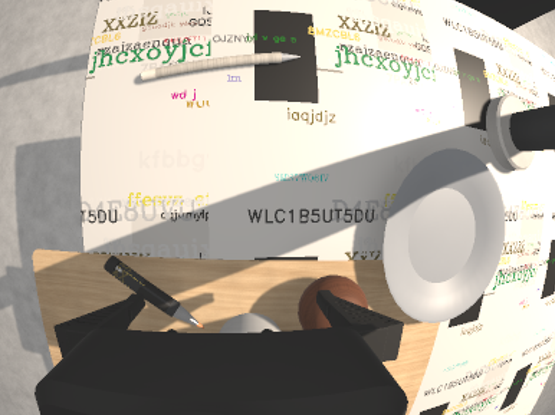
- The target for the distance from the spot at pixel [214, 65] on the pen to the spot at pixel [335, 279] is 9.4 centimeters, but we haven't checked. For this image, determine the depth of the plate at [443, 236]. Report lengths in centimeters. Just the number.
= 25.7
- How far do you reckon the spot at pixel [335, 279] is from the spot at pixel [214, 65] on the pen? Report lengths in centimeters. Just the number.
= 19.4
